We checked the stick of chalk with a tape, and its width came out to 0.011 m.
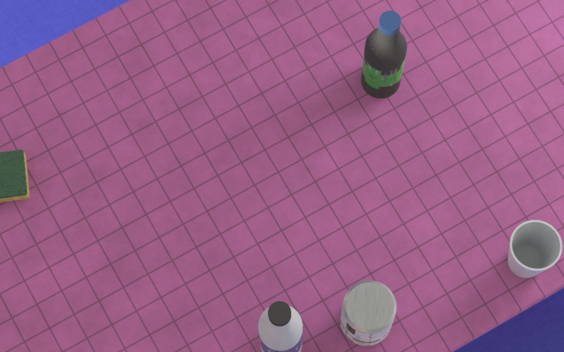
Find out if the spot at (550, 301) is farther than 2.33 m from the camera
yes

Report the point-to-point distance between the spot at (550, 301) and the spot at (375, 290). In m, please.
0.91

